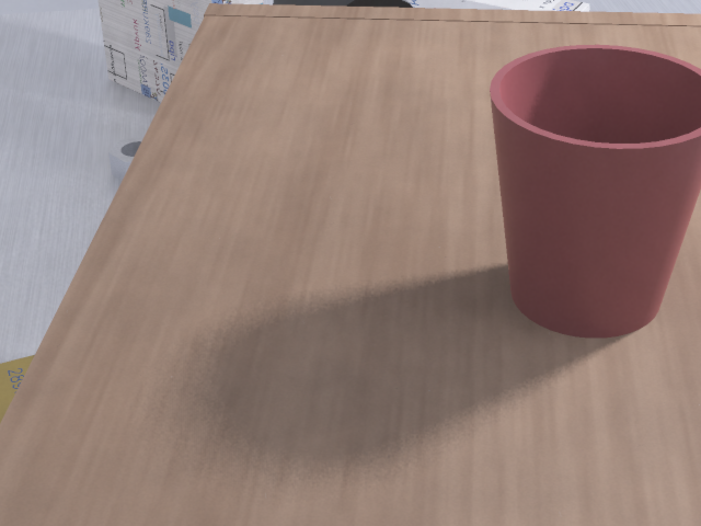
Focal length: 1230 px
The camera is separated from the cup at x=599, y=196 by 0.364 metres.
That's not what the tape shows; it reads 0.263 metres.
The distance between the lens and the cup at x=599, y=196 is 0.263 metres.
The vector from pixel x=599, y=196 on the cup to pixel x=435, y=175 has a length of 0.098 metres.
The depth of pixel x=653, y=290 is 0.287 metres.
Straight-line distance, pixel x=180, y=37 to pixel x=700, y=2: 0.402 metres.
